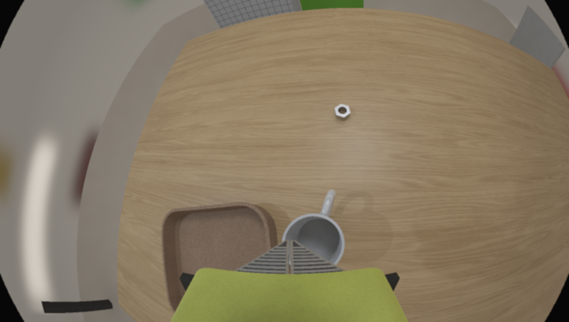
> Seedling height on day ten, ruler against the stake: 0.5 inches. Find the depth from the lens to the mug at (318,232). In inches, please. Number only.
10.7
